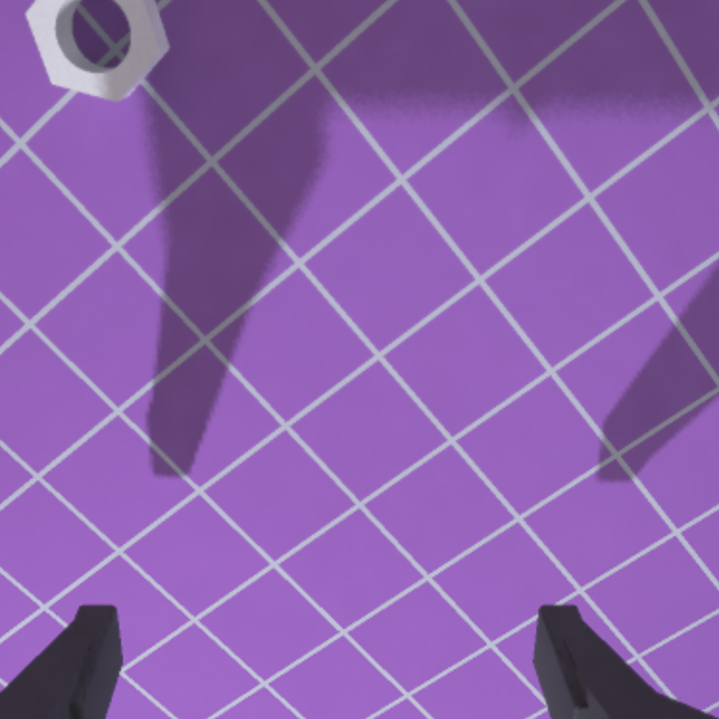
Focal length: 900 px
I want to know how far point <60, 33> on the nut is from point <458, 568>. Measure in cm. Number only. 13.4
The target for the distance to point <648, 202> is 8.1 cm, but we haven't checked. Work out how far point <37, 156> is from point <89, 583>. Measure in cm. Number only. 9.6
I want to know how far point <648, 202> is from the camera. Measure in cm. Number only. 17.2
